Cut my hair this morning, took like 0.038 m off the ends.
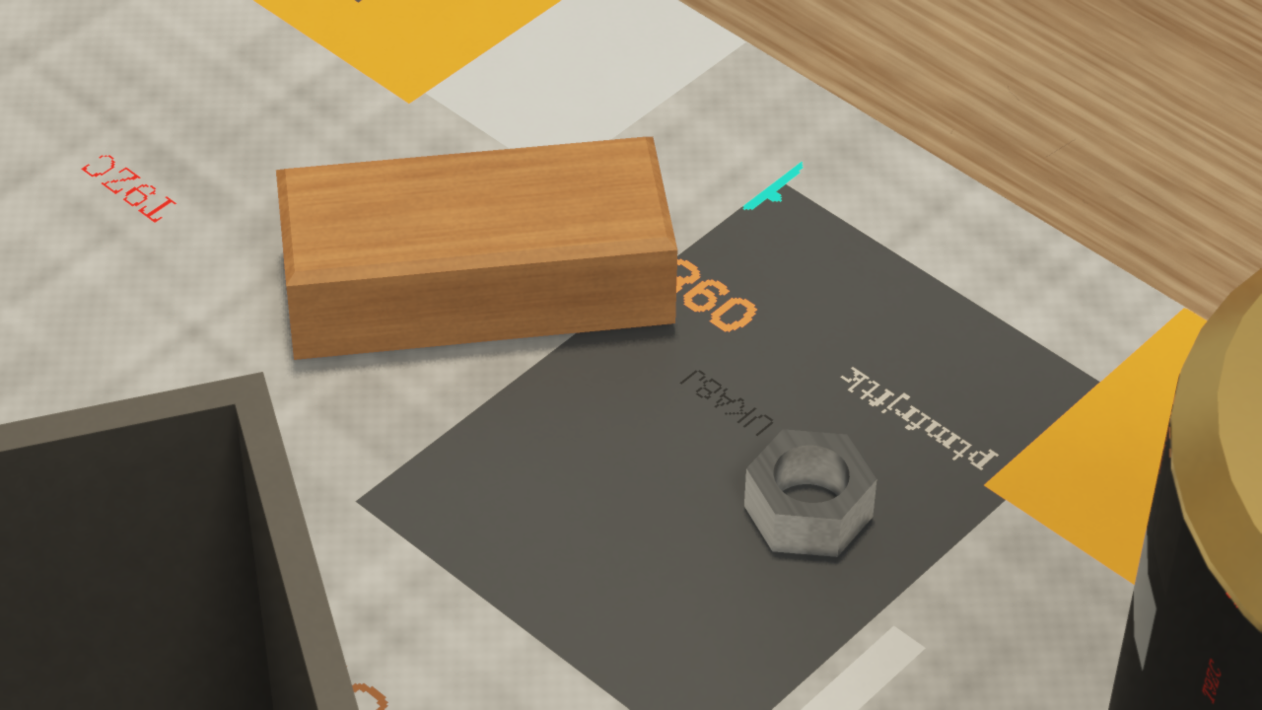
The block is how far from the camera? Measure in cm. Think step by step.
Physical size ~ 2.9 cm
Edge pixels: (471, 152), (488, 340)
Size in the image = sqrt((488 - 471)**2 + (340 - 152)**2) = 189 px
Focal length ~ 3020 px
Distance = focal length * physical size / size in the image = 3020 * 2.9 / 189 = 46.3 cm
